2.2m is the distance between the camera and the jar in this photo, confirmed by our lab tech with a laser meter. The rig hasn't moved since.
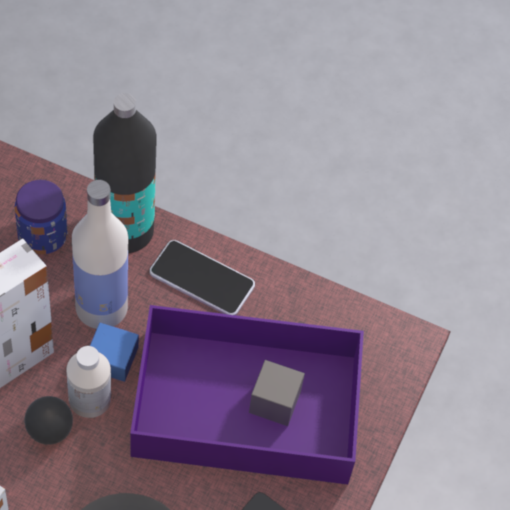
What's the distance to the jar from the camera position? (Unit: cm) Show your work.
Depth = 220.0 cm (as stated)
No estimate is needed, so the answer is 220.0 cm.
